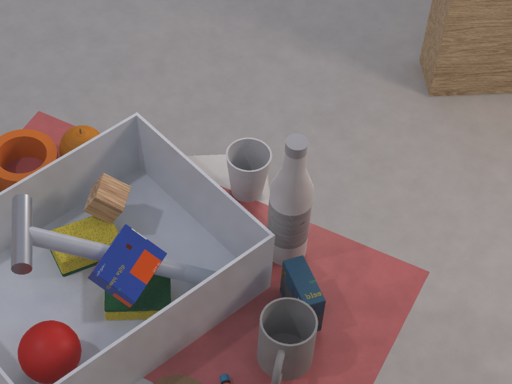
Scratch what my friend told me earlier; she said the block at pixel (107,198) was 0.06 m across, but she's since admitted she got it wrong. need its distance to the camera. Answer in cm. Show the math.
True size ≈ 5.4 cm
Opposite edges: (90, 190), (124, 206)
Size in the image = sqrt((124 - 90)^2 + (206 - 190)^2) = 38 px
Focal length ≈ 1080 px
Depth = focal length * true size / size in the image = 1080 * 5.4 / 38 = 153.5 cm
